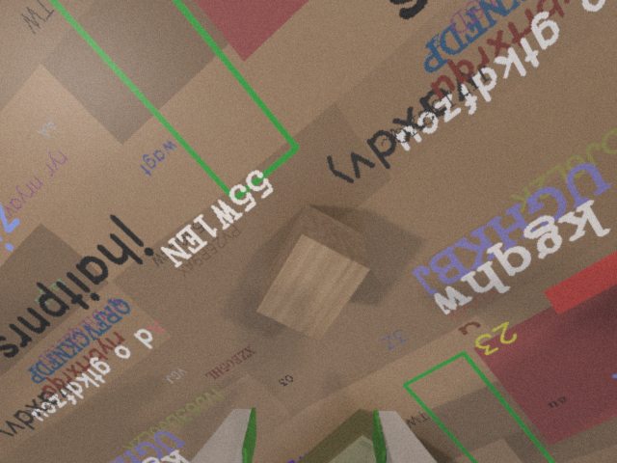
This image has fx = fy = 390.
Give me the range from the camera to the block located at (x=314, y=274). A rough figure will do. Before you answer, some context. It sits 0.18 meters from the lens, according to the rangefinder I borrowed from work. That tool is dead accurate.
0.18 meters
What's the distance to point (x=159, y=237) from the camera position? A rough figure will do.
approx. 0.22 meters
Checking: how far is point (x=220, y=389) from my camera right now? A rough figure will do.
approx. 0.27 meters
